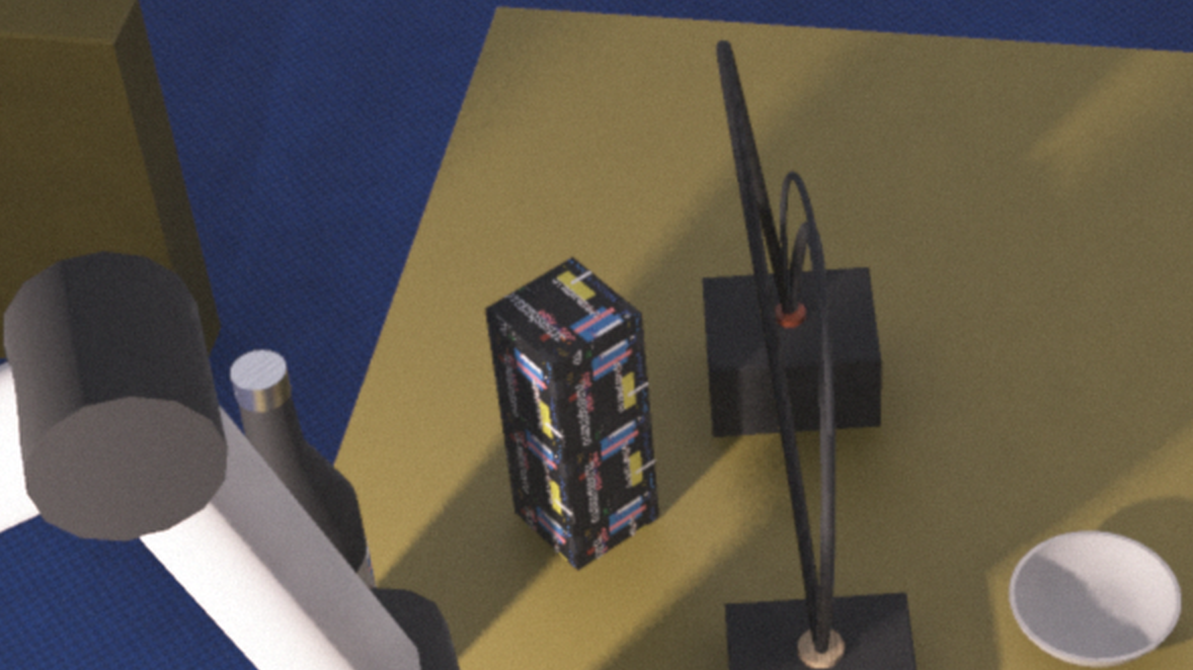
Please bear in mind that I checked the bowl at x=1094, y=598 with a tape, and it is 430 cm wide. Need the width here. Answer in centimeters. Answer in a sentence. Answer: That 430 cm doesn't fit this picture. I'd estimate 10 cm.
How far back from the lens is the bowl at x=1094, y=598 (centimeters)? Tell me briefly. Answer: Roughly 164 cm.
